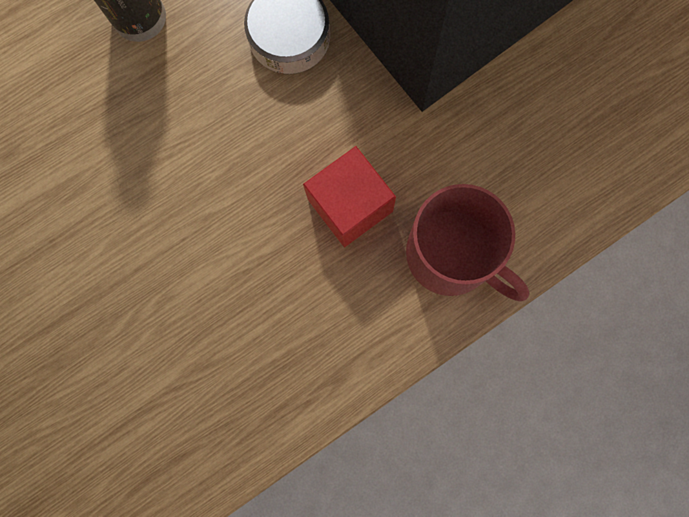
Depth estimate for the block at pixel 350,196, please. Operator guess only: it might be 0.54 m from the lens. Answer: 0.594 m
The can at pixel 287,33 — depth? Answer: 0.649 m
